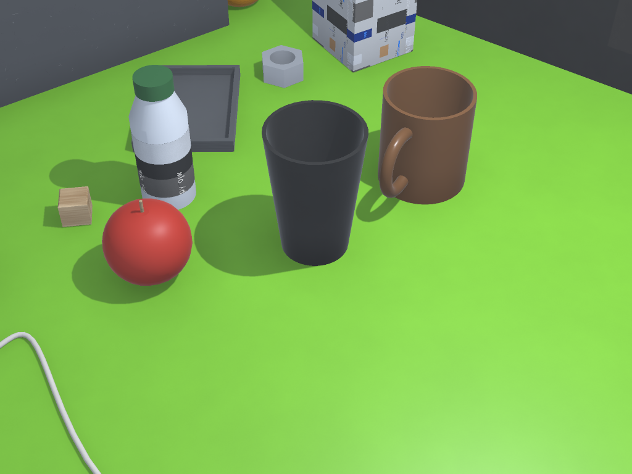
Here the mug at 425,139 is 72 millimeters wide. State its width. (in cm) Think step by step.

Real span ≈ 7.2 cm (given)
No estimate is needed, so the answer is 7.2 cm.
